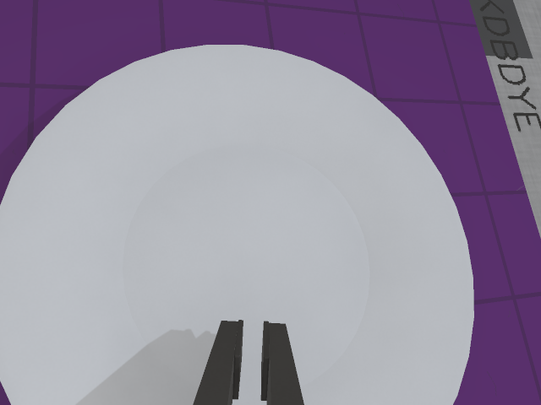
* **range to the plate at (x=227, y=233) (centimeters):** 16.5
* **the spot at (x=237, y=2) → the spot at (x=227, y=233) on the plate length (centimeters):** 12
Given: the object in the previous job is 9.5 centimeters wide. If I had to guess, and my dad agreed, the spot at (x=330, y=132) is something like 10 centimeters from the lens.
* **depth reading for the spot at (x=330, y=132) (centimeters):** 18.4
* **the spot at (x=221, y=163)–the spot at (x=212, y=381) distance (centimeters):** 9.3
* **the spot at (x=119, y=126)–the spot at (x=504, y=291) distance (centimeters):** 19.1
